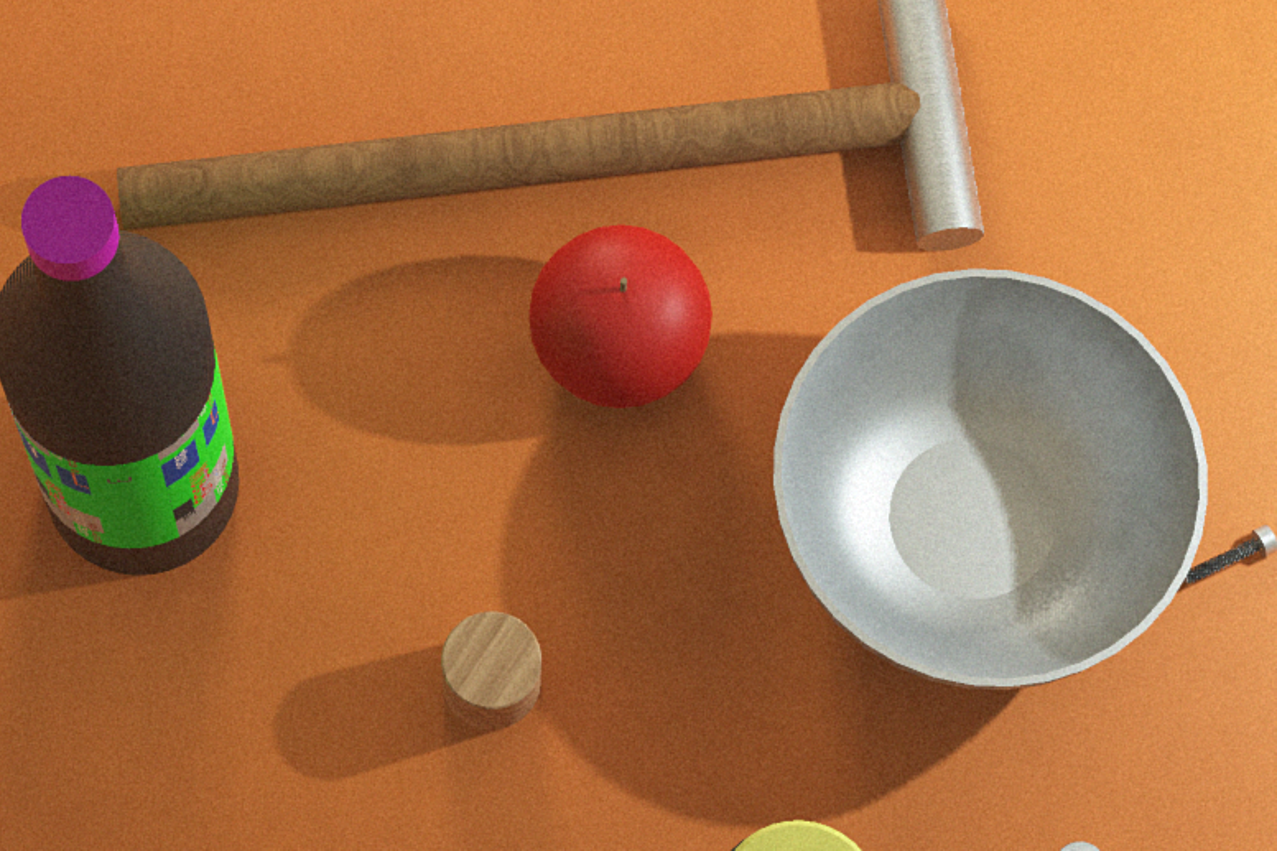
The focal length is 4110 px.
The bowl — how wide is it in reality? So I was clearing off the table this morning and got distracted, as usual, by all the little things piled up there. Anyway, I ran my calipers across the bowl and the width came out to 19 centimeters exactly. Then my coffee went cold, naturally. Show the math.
Actual size = 19.0 cm (as stated)
So the width is 19.0 cm.
